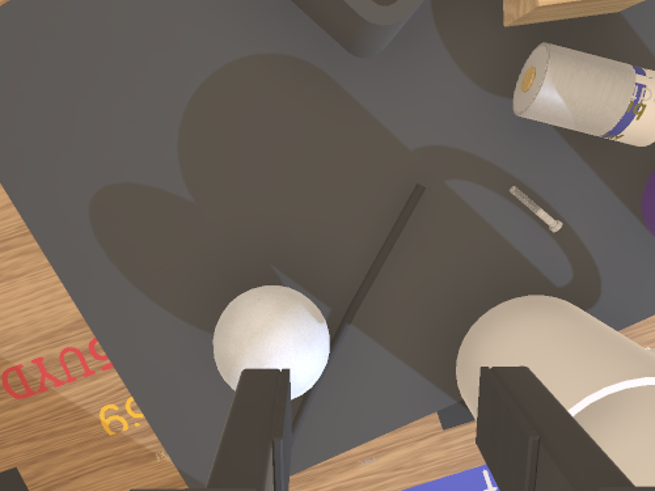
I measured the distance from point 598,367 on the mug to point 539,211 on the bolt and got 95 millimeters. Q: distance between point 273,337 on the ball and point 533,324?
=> The direct distance between point 273,337 on the ball and point 533,324 works out to 123 millimeters.
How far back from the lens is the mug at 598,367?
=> The range from the camera to the mug at 598,367 is 197 millimeters.
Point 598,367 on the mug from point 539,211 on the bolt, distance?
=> Taking depth into account, point 598,367 on the mug and point 539,211 on the bolt are 95 millimeters apart.
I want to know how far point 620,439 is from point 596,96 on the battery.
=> The segment joining point 596,96 on the battery and point 620,439 has a length of 165 millimeters.
